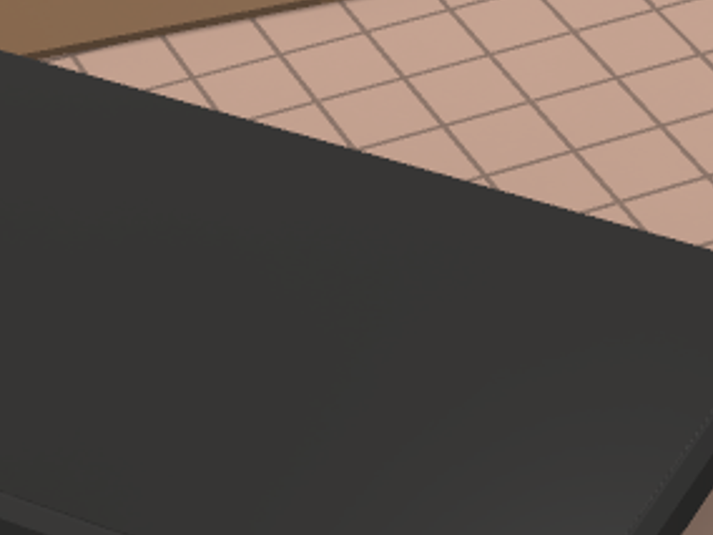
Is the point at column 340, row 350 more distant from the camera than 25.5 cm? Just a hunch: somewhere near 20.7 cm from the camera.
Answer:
Yes.
